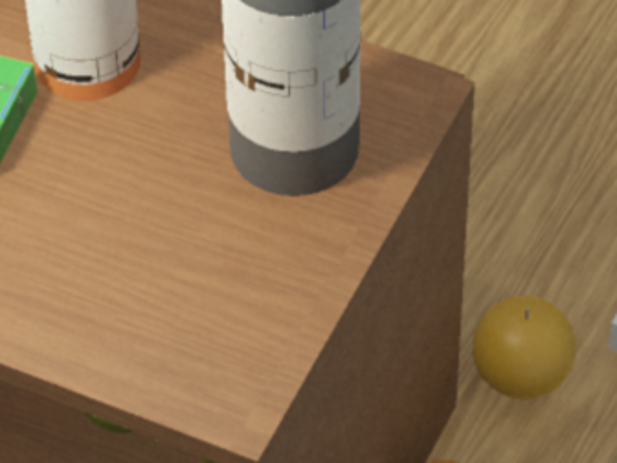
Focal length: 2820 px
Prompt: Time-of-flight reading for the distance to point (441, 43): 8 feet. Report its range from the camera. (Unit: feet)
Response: 8 feet

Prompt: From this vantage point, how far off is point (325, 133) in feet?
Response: approximately 5.9 feet

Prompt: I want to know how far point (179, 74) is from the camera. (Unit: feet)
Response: approximately 6.3 feet

